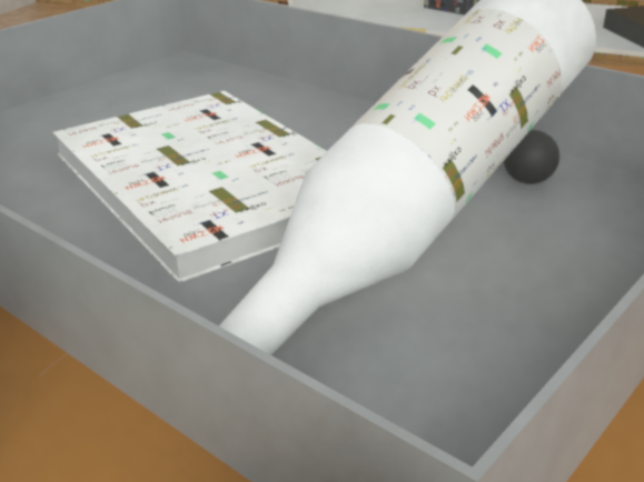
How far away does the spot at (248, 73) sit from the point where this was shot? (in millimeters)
801 millimeters
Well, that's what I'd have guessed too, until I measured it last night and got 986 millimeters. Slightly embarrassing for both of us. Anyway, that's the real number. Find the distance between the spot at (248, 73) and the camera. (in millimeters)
986 millimeters
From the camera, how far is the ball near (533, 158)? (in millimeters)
679 millimeters
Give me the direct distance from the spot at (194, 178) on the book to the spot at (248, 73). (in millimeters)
347 millimeters
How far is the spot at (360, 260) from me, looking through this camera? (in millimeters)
481 millimeters
